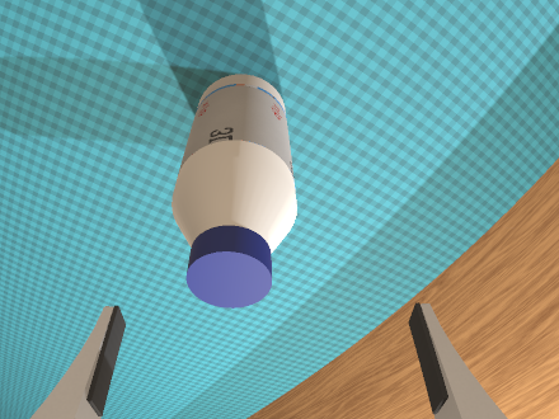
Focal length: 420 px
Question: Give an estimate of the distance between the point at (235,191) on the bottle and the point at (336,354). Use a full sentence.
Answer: The segment joining the point at (235,191) on the bottle and the point at (336,354) has a length of 12.4 inches.

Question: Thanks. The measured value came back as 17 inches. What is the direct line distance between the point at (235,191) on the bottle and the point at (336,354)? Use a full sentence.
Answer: The direct distance between the point at (235,191) on the bottle and the point at (336,354) works out to 17 inches.

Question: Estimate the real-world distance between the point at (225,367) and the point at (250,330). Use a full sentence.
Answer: Measured point to point, the point at (225,367) and the point at (250,330) are 4.1 inches apart.

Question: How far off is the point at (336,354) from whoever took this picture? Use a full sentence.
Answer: The point at (336,354) sits 22.4 inches from the camera.

